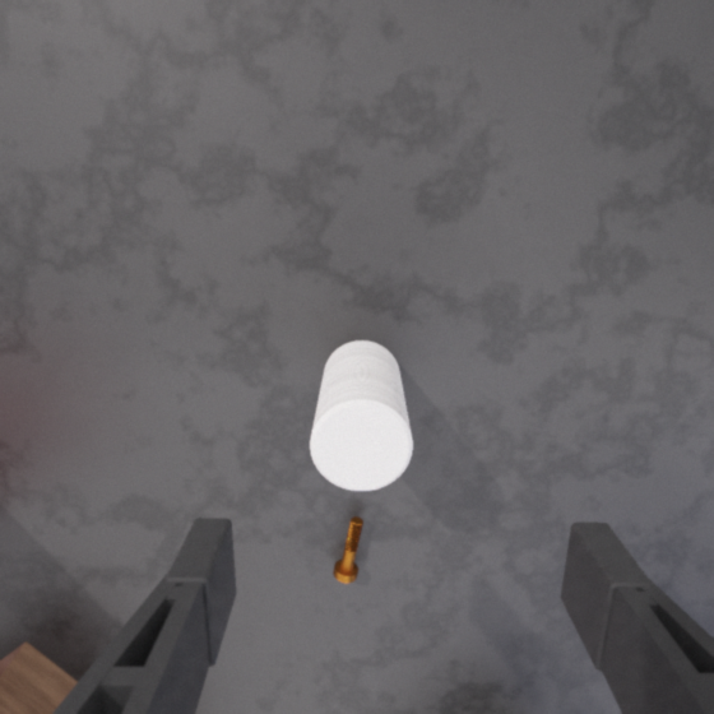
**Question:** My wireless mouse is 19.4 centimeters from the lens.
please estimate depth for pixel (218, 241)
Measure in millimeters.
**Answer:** ~208 millimetres

